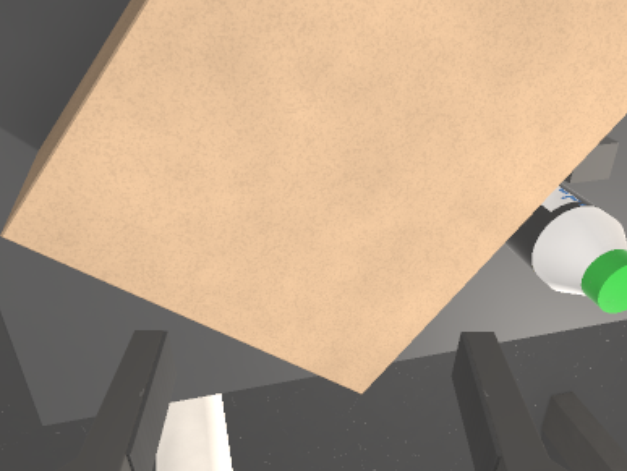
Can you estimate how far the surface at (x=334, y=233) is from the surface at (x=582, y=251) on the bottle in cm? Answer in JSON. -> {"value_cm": 13}
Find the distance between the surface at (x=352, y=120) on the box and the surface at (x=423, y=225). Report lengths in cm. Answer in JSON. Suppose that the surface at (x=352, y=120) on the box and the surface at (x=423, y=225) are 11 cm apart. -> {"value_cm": 11}
